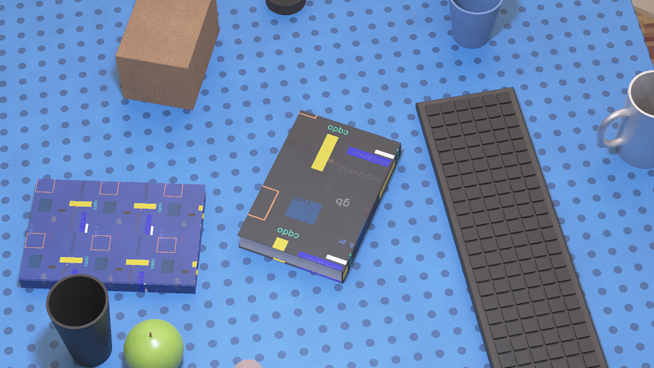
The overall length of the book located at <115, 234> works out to 21 centimetres.
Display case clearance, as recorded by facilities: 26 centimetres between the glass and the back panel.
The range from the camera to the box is 185 centimetres.
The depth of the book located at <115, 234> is 177 centimetres.
